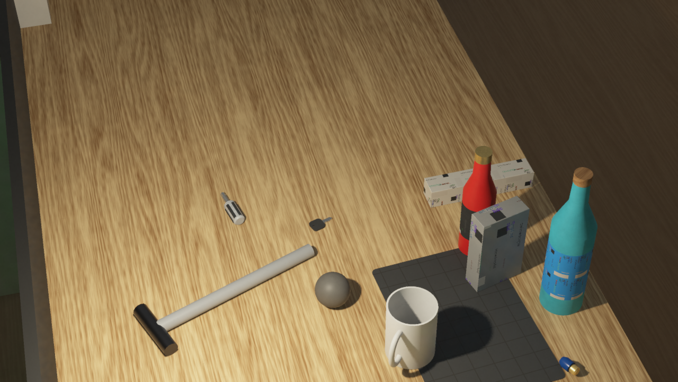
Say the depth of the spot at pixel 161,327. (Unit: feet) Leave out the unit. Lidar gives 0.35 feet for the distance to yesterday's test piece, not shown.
6.6

